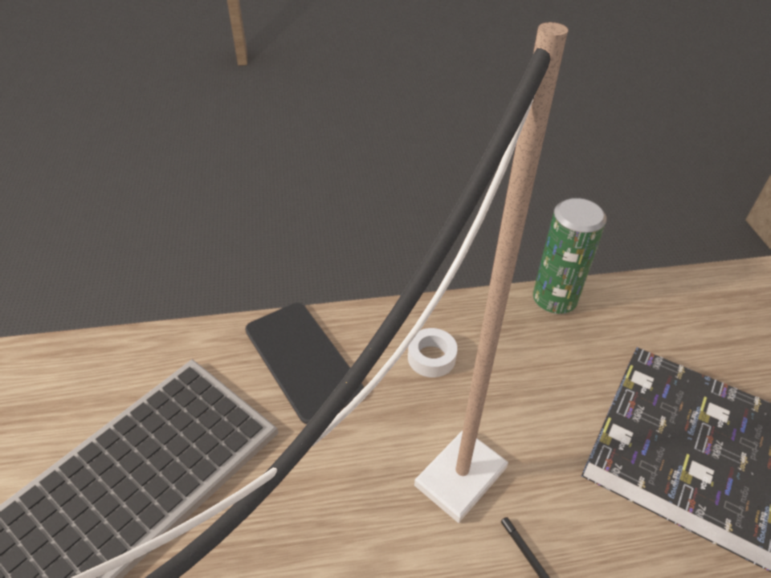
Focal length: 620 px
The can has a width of 5 cm.
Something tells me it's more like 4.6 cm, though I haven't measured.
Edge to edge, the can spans 5 cm.
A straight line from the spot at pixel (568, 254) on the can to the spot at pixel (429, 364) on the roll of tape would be 18.6 cm long.
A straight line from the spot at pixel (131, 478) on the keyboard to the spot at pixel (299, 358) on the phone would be 19.8 cm long.
